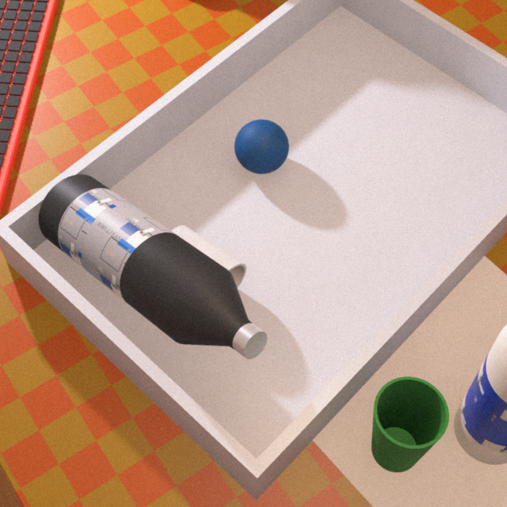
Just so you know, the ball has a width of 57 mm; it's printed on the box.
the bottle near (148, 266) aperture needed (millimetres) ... 74
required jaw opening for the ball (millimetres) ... 57
